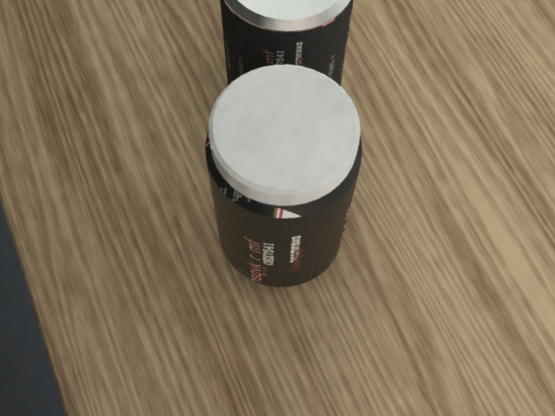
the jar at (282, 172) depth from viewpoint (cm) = 31.9
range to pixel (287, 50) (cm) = 38.7
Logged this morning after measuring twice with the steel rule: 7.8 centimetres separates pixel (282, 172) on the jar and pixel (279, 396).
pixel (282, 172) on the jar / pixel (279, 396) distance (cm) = 7.8
